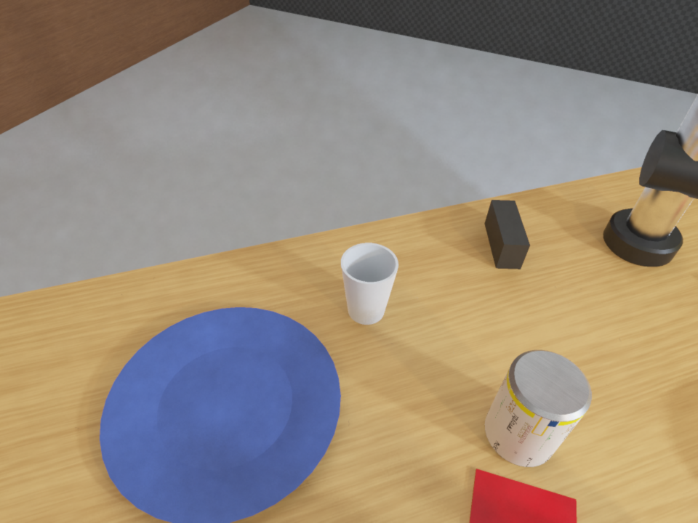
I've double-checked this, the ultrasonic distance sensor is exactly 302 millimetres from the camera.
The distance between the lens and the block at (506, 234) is 672 millimetres.
